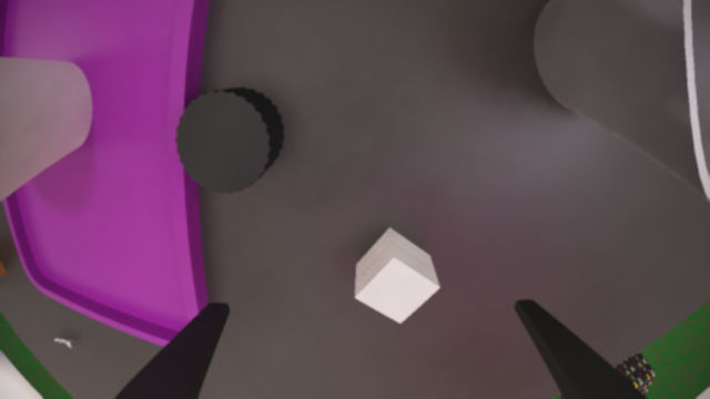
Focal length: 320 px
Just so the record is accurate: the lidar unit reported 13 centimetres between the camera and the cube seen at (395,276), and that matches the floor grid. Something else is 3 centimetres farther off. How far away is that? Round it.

16 centimetres

